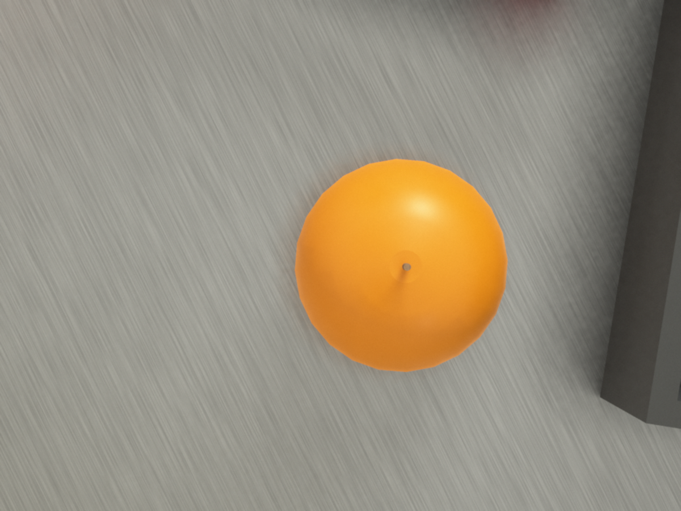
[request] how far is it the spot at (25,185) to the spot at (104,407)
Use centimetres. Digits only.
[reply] 9.5
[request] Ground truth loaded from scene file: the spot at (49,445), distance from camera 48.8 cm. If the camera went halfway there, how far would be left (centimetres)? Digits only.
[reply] 24.4
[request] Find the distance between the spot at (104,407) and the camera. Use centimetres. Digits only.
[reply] 48.8
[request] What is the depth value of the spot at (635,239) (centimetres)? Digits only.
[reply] 47.1
